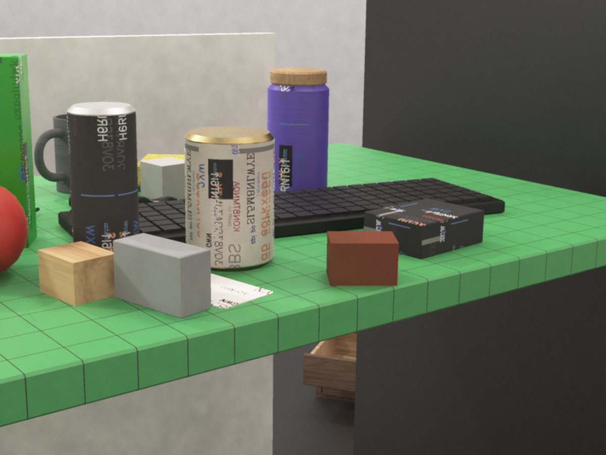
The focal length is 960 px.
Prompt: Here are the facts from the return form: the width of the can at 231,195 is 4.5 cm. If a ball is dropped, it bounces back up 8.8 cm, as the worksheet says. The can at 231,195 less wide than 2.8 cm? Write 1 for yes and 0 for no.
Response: 0

